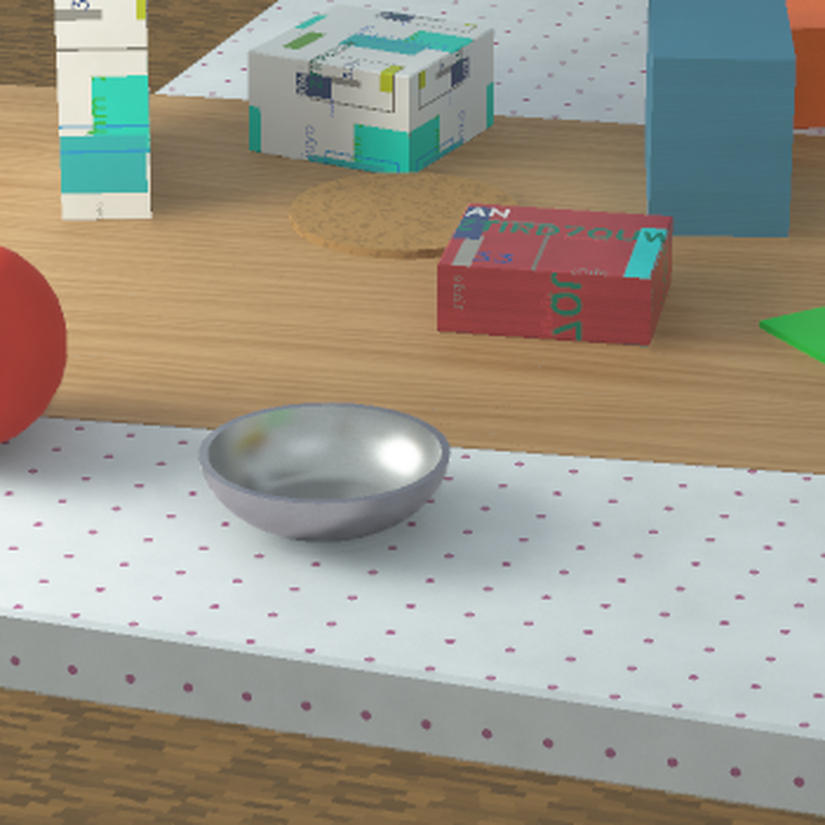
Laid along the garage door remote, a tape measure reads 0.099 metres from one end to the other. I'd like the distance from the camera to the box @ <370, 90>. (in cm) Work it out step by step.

Actual span ≈ 11.1 cm
Edge pixels: (249, 71), (491, 109)
Apparent span = √((491 - 249)² + (109 - 71)²) = 245 px
Focal length ≈ 3570 px
Distance = focal length · actual span / apparent span = 3570 · 11.1 / 245 = 161.7 cm
